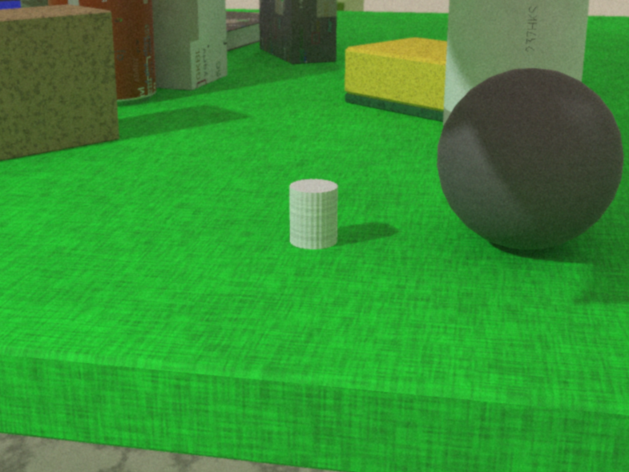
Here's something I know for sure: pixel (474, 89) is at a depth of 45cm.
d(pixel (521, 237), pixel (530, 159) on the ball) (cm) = 4
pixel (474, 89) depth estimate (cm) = 45
